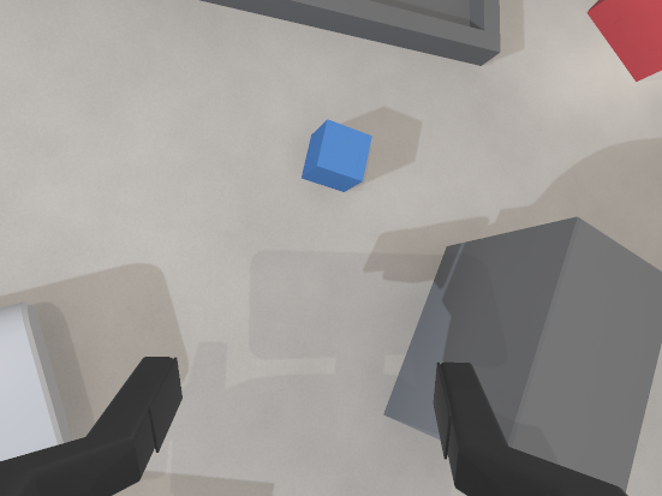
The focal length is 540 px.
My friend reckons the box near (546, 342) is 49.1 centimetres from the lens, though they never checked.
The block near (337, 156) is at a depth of 18.7 centimetres.
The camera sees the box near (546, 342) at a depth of 14.4 centimetres.
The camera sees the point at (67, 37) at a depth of 17.8 centimetres.
